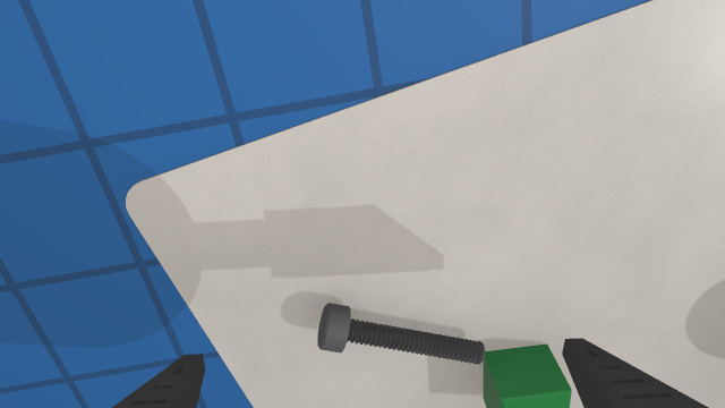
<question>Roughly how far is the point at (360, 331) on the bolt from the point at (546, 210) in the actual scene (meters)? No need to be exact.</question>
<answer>0.07</answer>
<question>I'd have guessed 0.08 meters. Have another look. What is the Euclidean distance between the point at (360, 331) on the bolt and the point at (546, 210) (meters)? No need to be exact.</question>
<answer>0.07</answer>
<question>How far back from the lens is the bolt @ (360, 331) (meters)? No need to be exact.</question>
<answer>0.17</answer>
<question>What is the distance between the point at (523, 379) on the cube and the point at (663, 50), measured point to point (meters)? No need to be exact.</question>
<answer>0.11</answer>
